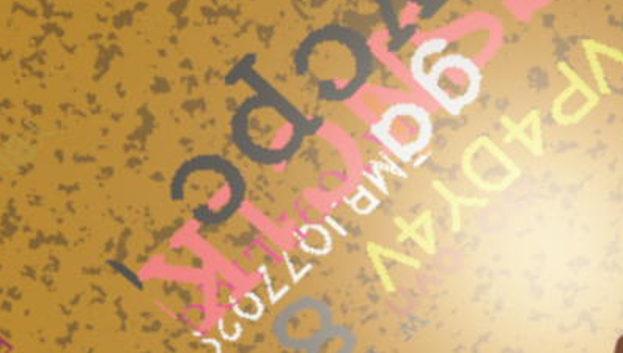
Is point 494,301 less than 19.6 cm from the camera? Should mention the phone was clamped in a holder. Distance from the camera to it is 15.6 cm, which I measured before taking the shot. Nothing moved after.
Yes.
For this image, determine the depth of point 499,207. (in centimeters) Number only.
15.1
